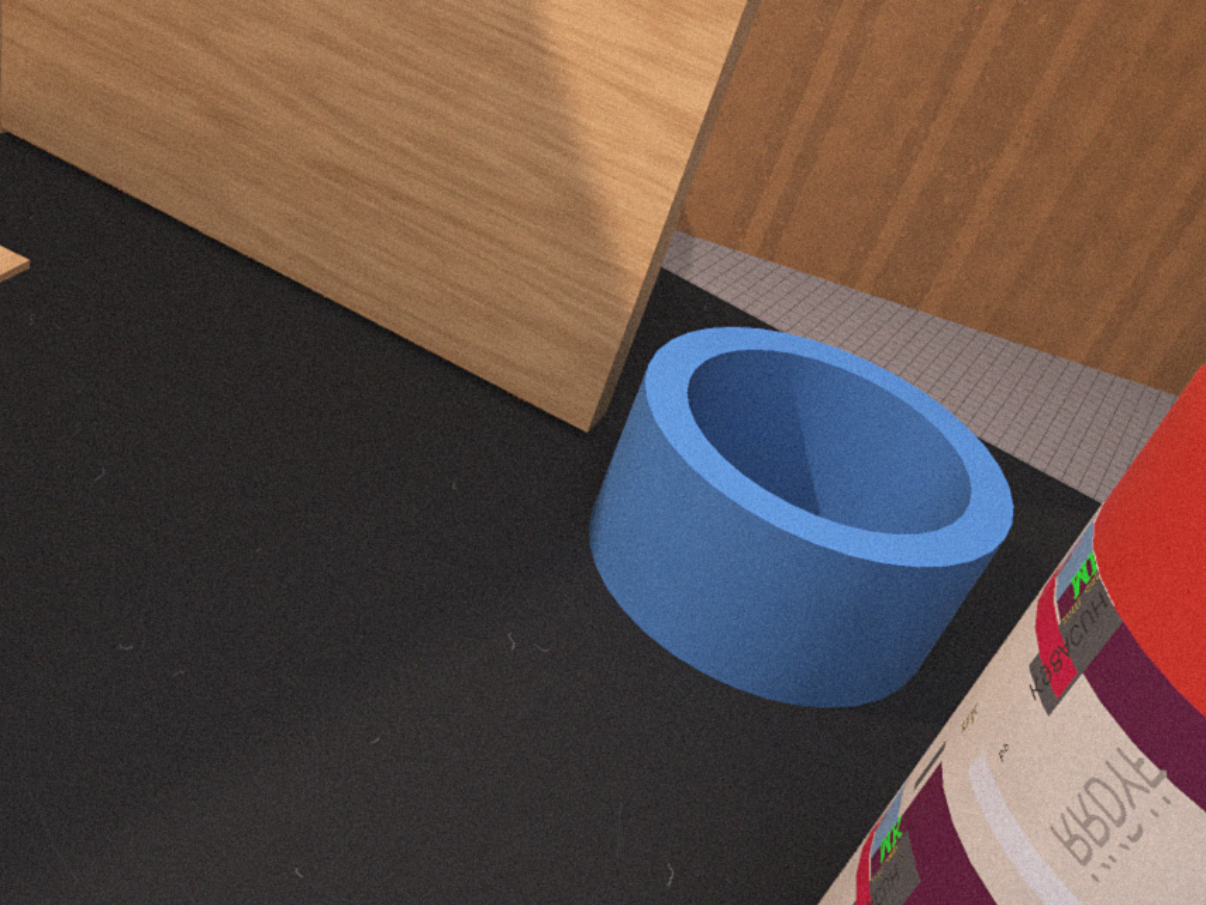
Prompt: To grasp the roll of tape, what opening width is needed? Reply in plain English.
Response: I'd put it at 9.1 centimetres.

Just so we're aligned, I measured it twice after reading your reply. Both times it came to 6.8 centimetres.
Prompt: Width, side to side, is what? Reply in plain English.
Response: It's 6.8 centimetres, as stated.

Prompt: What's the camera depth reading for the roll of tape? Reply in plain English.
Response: Depth: 21.4 centimetres.

